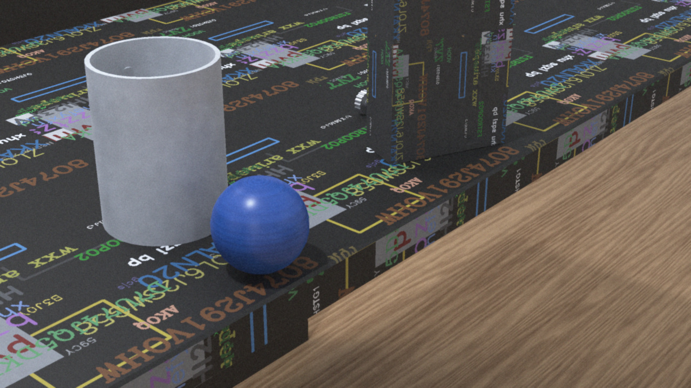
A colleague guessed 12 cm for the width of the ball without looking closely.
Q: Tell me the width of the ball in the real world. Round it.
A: Roughly 6 cm.
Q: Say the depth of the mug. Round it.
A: Roughly 60 cm.
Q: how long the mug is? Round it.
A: That's around 13 cm.
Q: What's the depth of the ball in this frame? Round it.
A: The ball sits about 57 cm away.
